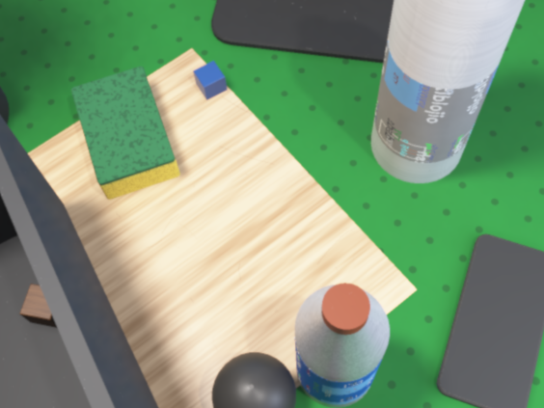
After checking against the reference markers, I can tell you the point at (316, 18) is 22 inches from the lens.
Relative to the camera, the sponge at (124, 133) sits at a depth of 20 inches.
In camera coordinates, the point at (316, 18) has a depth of 22 inches.
